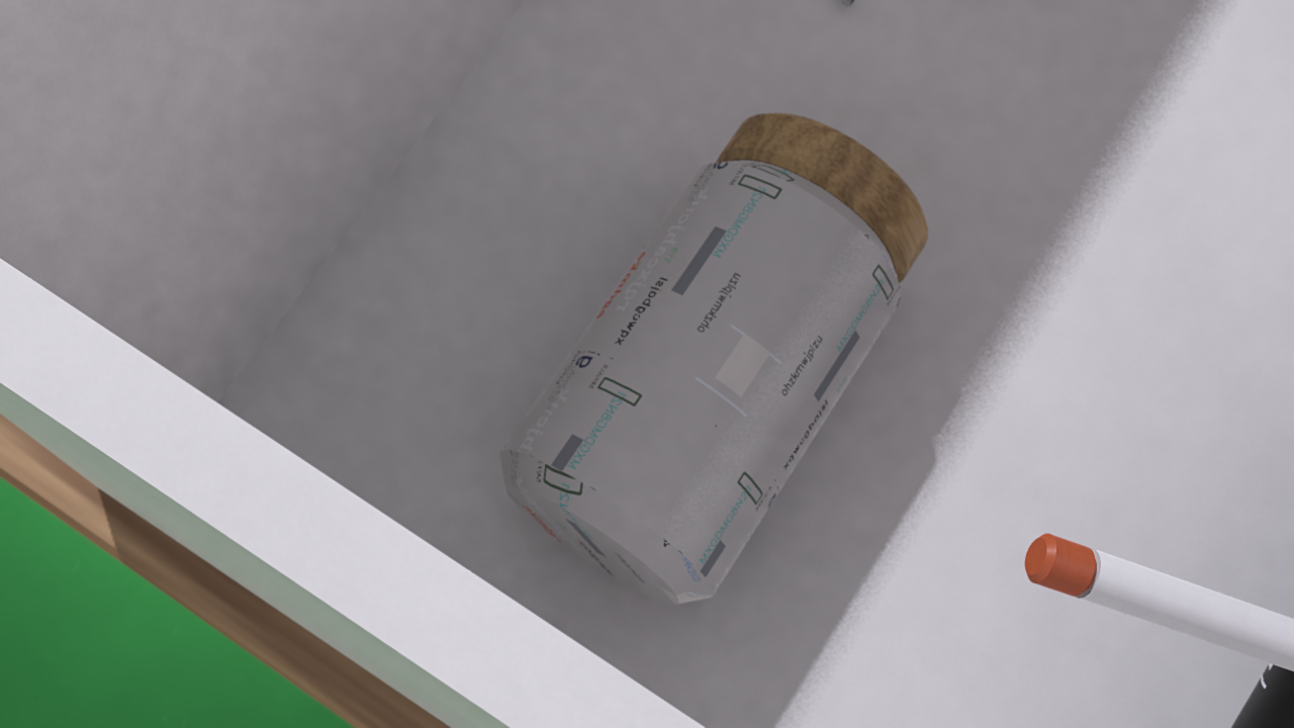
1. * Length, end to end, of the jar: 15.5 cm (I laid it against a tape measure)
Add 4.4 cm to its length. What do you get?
19.9 cm
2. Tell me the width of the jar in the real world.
roughly 7.6 cm
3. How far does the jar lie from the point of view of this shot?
roughly 47 cm
